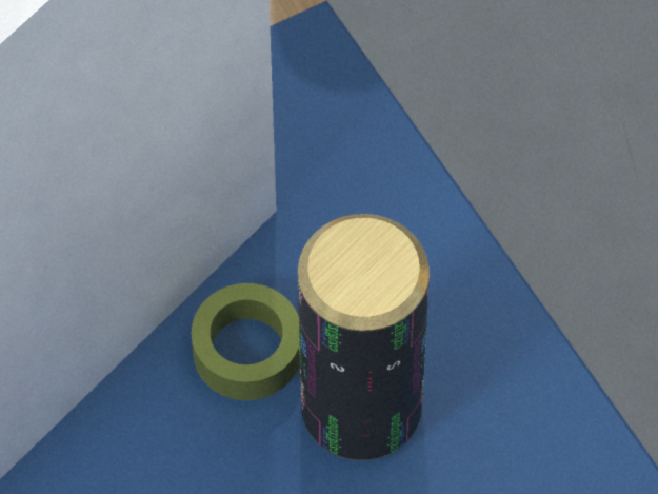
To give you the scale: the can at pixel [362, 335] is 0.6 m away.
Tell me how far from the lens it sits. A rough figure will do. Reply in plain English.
0.6 m from the camera.

